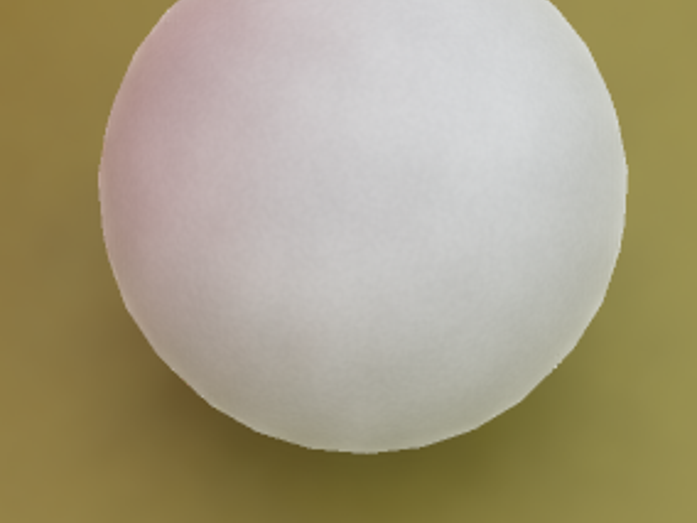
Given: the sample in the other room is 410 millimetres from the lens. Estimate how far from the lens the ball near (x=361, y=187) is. approximately 310 millimetres
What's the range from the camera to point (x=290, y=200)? approximately 312 millimetres
